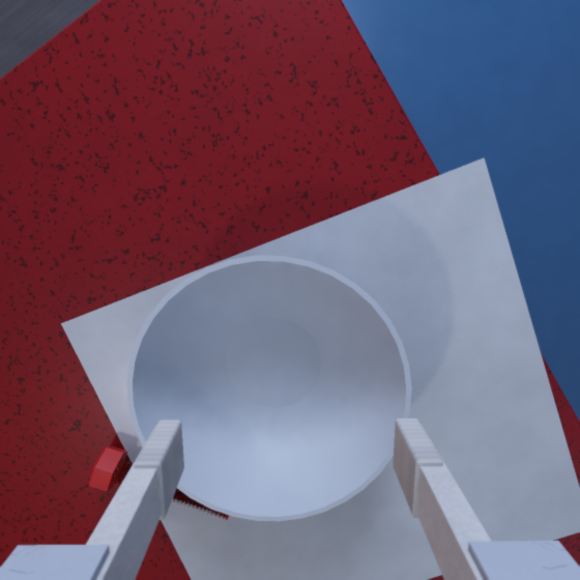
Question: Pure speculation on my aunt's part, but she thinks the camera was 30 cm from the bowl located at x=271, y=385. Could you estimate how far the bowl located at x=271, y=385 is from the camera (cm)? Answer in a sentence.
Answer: Seen from the camera, the bowl located at x=271, y=385 lies at a depth of 27.5 centimeters.

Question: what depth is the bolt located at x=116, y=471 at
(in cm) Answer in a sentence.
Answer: Measured from the camera, the bolt located at x=116, y=471 is 27.2 centimeters away.

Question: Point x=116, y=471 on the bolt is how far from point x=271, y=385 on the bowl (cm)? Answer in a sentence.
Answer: Point x=271, y=385 on the bowl and point x=116, y=471 on the bolt are 11.9 centimeters apart.

